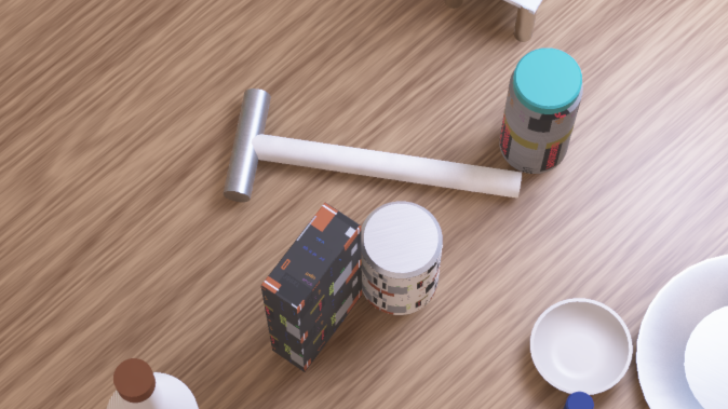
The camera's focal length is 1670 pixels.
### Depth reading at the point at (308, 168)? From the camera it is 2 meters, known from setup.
2 meters

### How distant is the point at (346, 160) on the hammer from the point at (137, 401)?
about 0.53 meters

